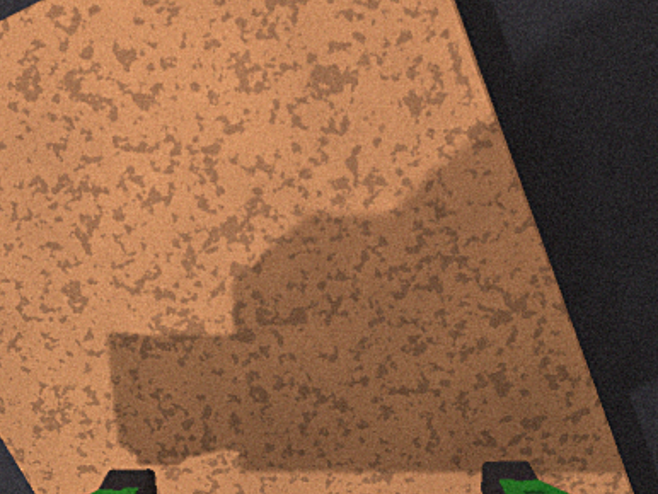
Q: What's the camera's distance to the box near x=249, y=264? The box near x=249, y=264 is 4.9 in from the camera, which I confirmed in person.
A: 4.9 in
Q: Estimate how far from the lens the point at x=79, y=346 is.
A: 5 in
